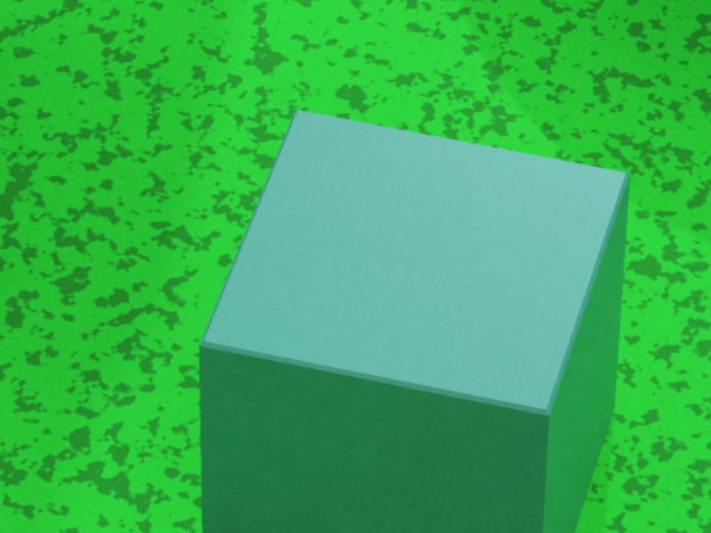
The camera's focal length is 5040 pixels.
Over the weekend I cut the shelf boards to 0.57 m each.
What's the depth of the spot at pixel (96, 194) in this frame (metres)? 0.82 m.
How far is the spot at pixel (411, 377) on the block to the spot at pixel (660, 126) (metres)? 0.13 m.
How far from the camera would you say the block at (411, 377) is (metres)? 0.72 m.
